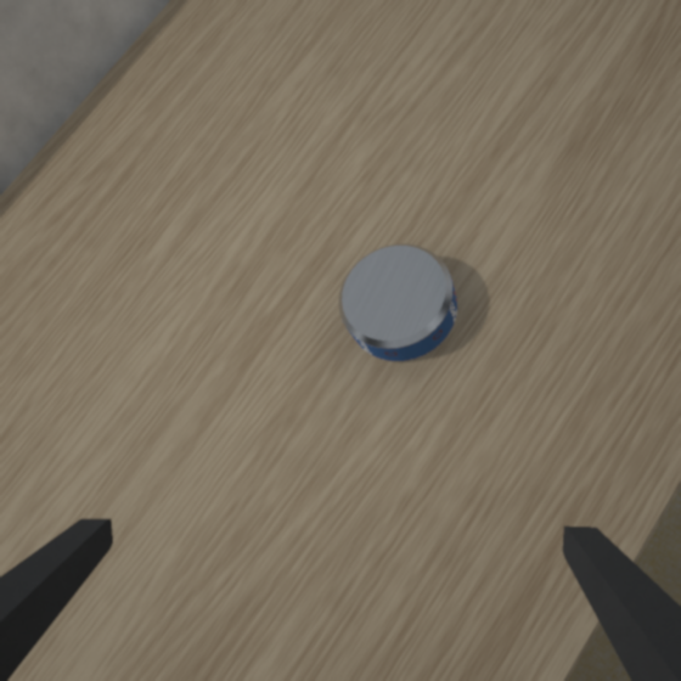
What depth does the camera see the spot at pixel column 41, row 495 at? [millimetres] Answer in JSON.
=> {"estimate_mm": 494}
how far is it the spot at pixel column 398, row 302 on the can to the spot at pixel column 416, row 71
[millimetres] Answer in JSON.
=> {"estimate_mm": 260}
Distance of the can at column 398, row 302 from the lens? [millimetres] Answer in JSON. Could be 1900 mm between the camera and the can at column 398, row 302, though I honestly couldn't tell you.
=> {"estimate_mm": 421}
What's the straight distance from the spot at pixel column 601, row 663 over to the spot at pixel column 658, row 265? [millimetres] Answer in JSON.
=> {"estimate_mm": 887}
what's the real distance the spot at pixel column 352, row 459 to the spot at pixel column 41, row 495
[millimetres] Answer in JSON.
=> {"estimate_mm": 272}
